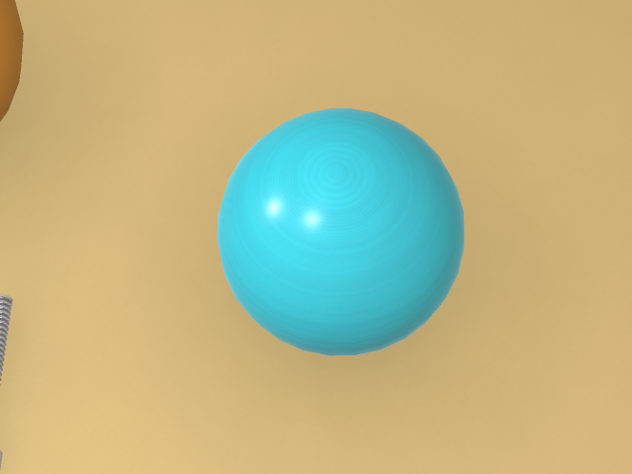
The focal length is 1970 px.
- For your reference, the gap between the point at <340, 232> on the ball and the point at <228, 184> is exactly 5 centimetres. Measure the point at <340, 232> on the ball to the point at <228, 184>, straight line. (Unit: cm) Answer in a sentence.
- Measured in 3D, the distance from the point at <340, 232> on the ball to the point at <228, 184> is 5 centimetres.
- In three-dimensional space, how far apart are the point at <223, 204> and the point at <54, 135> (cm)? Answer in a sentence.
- Measured point to point, the point at <223, 204> and the point at <54, 135> are 10 centimetres apart.
